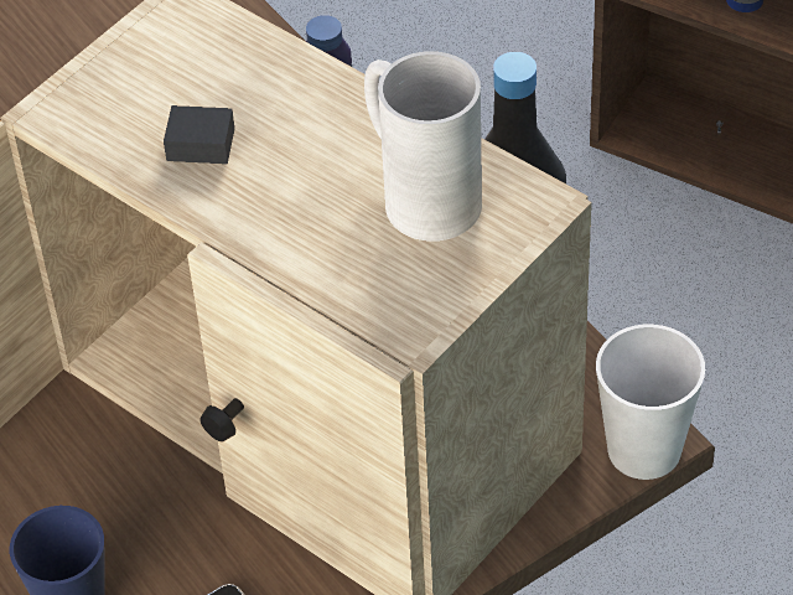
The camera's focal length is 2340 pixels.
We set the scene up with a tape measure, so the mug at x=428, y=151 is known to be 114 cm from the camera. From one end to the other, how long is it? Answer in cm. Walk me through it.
Depth: about 114.0 cm, as given
Opposite edges: (416, 54), (449, 238)
Size in pixels = sqrt((449 - 416)^2 + (238 - 54)^2) = 187 px
Actual size = depth * size in pixels / focal length = 114.0 * 187 / 2340 = 9.1 cm
